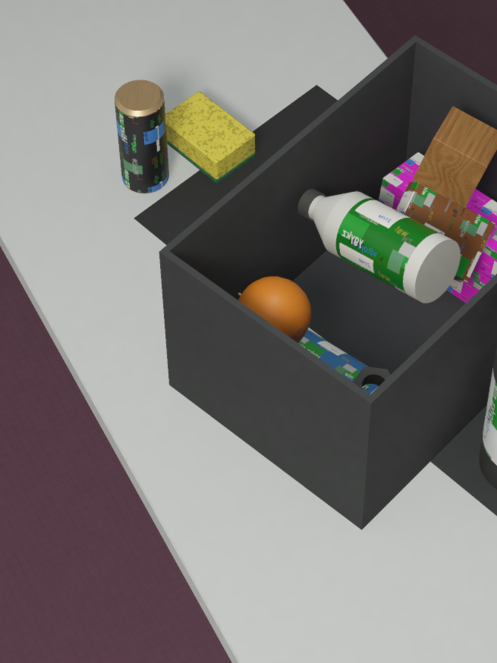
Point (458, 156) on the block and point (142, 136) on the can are 1.2 ft apart.
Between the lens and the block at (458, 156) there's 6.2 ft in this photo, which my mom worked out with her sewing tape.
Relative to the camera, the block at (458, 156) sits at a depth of 6.2 ft.
